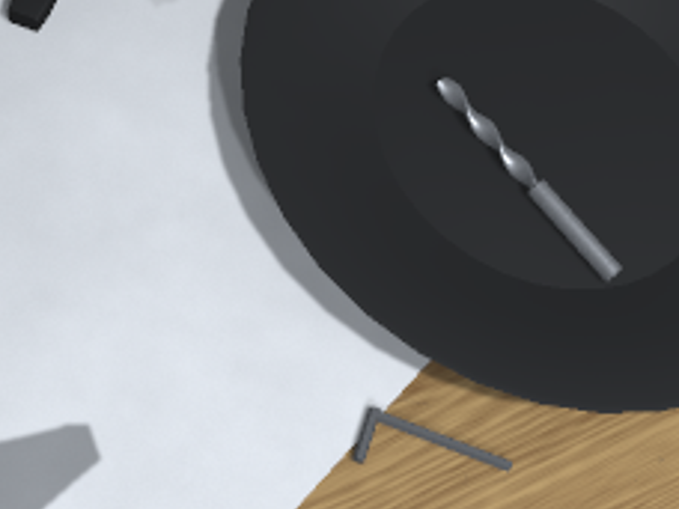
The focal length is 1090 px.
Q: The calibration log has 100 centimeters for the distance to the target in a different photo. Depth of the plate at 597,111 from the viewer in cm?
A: 40.8 centimeters.
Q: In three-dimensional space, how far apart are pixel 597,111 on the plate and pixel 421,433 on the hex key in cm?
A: 14.8 centimeters.
